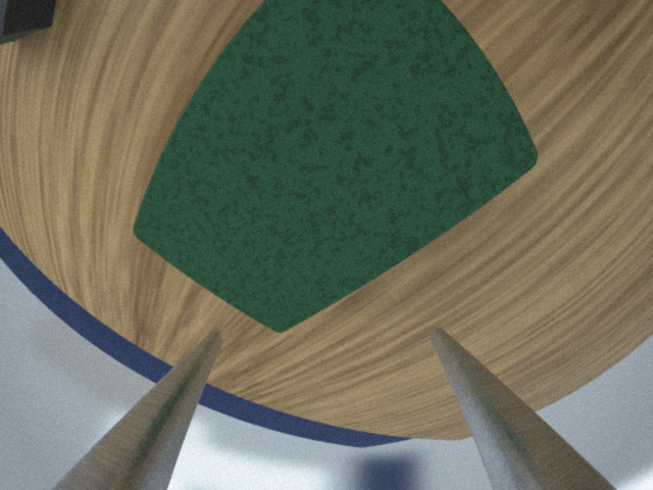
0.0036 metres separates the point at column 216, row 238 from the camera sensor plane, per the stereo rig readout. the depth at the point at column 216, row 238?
0.0036 metres can't be right. It looks like about 0.065 metres.
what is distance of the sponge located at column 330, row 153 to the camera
0.05 metres
